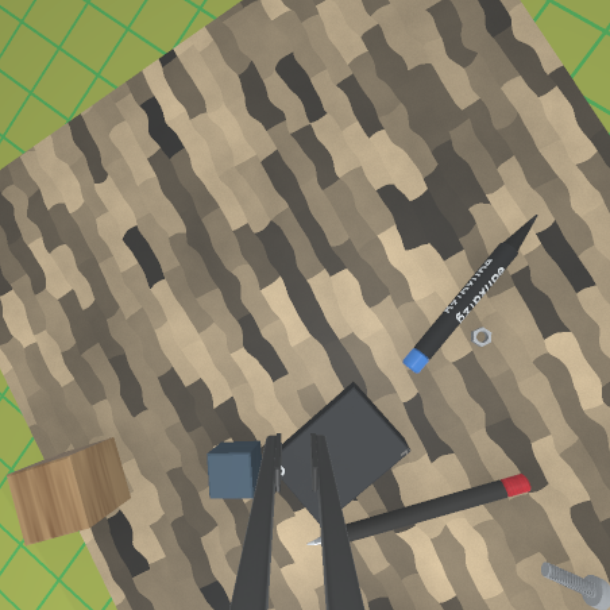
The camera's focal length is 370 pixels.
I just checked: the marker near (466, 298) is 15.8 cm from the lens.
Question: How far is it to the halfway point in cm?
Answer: 7.9

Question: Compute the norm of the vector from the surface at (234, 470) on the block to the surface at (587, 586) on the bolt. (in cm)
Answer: 15.1

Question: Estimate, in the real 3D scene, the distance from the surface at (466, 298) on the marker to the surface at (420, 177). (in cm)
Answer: 5.9

